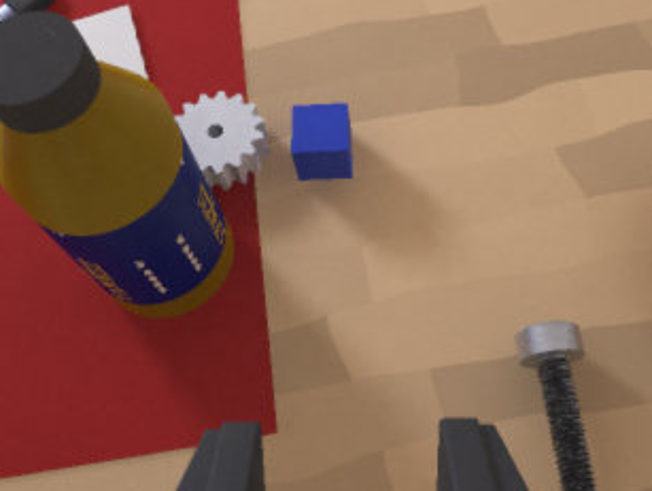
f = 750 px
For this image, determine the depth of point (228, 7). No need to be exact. Along the camera's viewing axis, point (228, 7) is 36 centimeters out.
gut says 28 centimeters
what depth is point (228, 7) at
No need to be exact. Along the camera's viewing axis, point (228, 7) is 36 centimeters out.
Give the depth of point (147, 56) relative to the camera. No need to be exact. Point (147, 56) sits 35 centimeters from the camera.
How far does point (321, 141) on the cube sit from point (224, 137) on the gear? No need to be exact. The direct distance between point (224, 137) on the gear and point (321, 141) on the cube works out to 4 centimeters.
